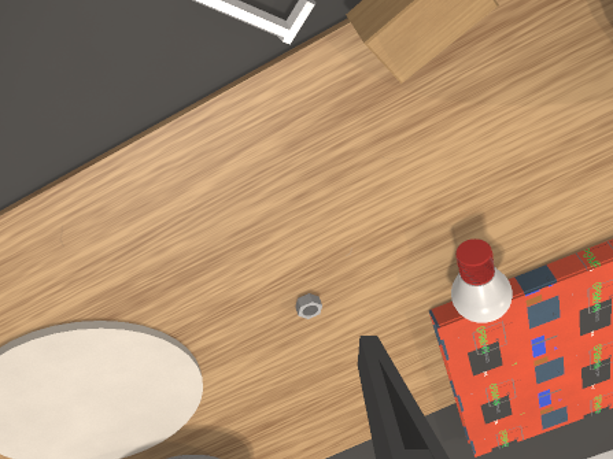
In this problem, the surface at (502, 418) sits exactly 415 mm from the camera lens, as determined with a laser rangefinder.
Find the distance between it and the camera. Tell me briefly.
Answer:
You said it's 415 mm.
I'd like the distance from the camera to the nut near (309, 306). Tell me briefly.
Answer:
Depth: 320 mm.
